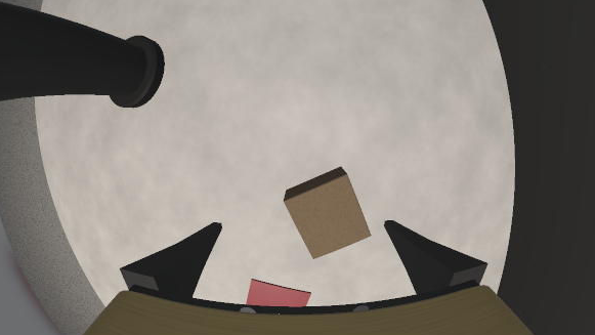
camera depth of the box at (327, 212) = 21 cm
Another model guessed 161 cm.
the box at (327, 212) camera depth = 21 cm
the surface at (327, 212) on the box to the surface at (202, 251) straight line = 13 cm
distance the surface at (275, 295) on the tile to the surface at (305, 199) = 16 cm
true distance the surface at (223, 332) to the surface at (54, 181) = 49 cm
